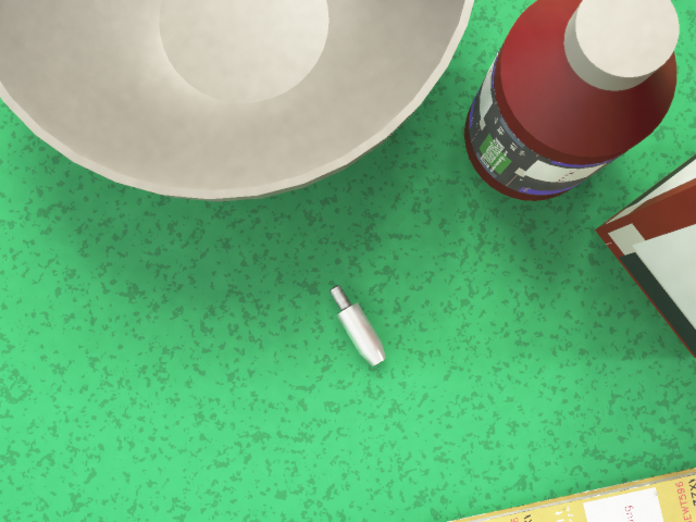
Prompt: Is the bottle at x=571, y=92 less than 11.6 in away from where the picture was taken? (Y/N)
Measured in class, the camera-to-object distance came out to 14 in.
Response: N

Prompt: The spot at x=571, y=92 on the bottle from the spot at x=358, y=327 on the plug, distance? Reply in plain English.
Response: 7.4 in

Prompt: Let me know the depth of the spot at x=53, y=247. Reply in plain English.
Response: That's 19.6 in.

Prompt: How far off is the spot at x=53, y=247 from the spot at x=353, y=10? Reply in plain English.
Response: It comes to 9.1 in.

